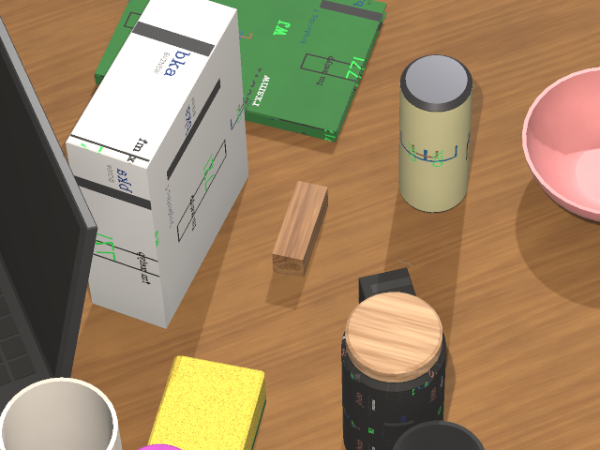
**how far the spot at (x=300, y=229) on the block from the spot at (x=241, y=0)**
I'd say 0.24 meters.

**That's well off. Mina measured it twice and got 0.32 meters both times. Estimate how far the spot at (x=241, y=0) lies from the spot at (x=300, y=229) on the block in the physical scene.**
It comes to 0.32 meters.

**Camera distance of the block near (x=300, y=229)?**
The camera is 2.51 meters from the block near (x=300, y=229).

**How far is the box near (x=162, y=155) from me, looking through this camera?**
2.3 meters.

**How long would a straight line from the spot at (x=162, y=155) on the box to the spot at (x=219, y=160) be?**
0.18 meters

